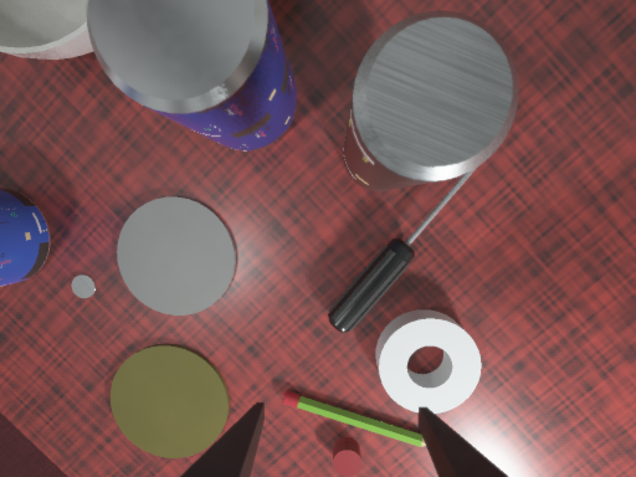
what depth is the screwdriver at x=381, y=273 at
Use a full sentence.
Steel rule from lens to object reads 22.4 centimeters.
The distance between the lens and the screwdriver at x=381, y=273 is 22.4 centimeters.
